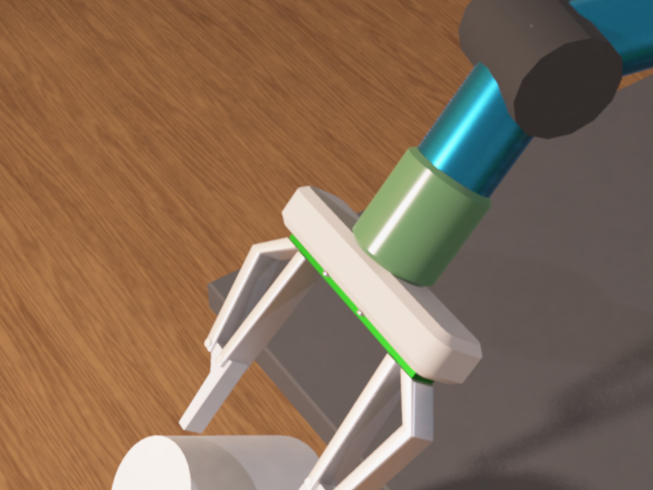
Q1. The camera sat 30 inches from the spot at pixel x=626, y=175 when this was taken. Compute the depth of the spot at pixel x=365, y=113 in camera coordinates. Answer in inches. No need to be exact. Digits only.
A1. 72

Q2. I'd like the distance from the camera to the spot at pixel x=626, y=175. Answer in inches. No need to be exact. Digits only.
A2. 30

